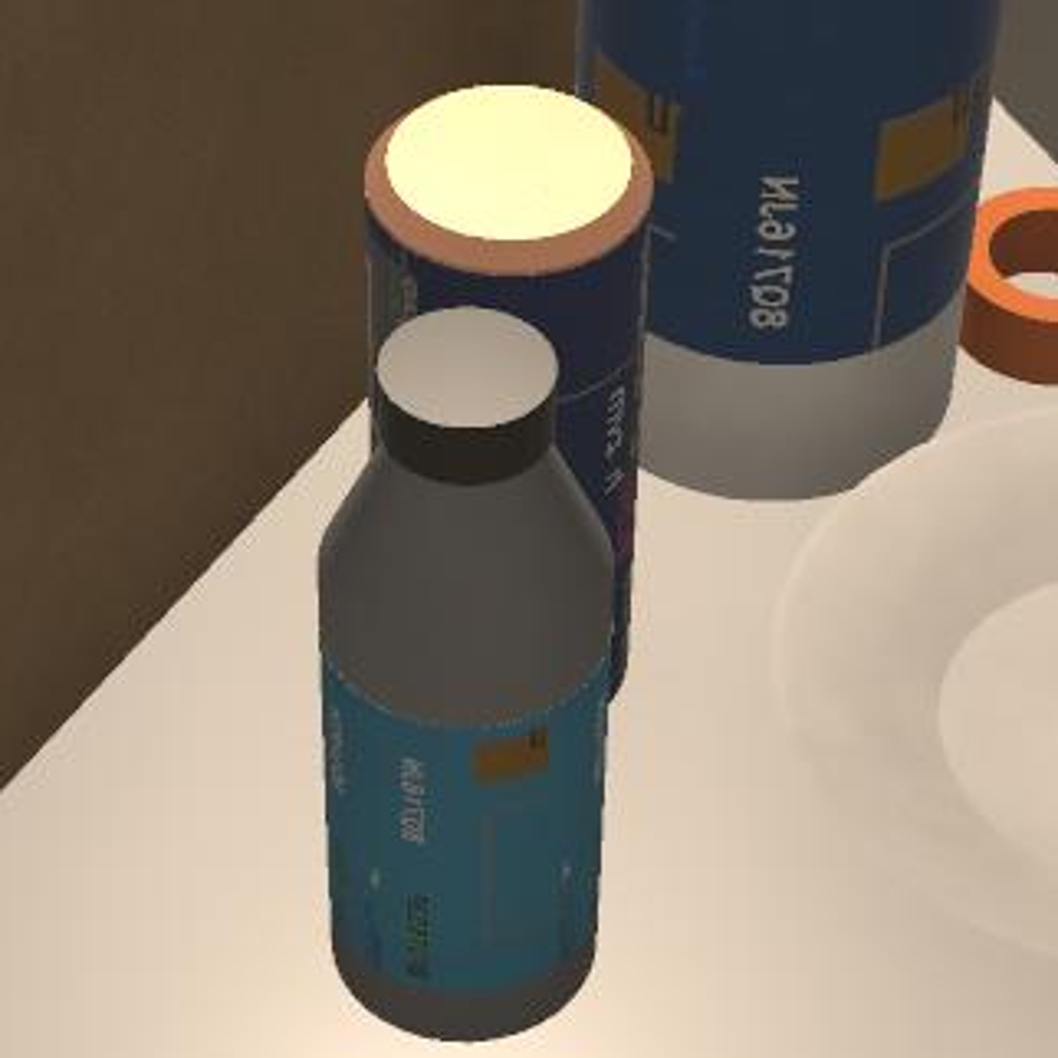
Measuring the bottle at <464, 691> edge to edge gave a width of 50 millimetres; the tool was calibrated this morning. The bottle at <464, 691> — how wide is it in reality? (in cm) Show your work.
Actual size: about 5.0 cm (from the question)
No estimate is needed, so the answer is 5.0 cm.
